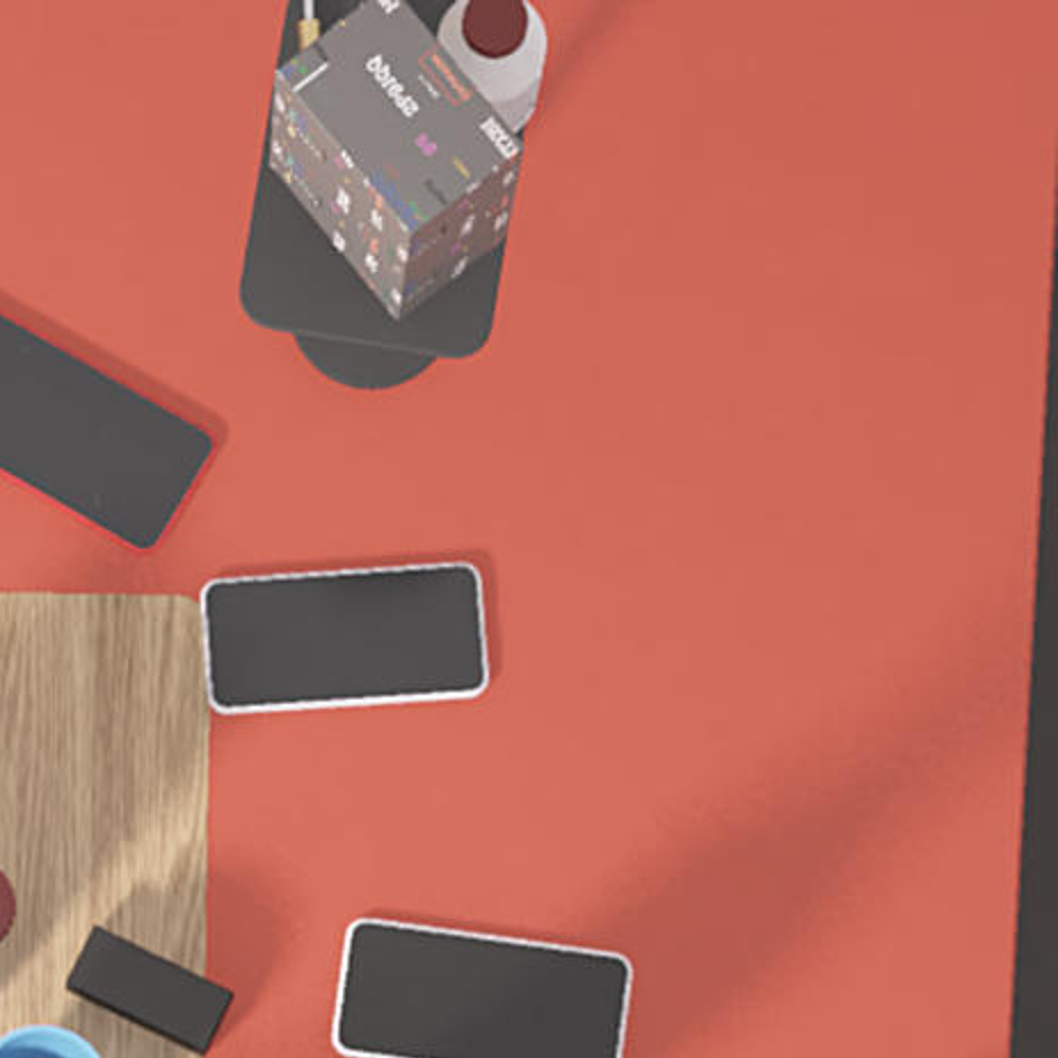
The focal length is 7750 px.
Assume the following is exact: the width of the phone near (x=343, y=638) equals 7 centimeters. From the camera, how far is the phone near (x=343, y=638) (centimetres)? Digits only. 405
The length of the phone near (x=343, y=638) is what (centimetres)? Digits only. 15
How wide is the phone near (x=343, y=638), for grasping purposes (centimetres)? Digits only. 7
